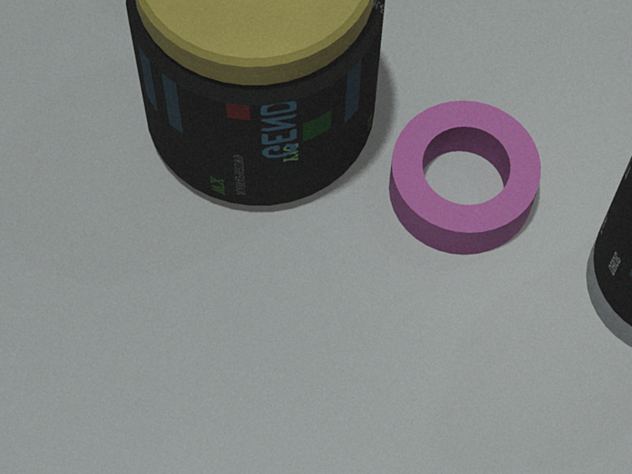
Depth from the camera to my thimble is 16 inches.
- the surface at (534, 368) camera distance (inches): 20.5
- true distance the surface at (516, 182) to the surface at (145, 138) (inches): 5.5
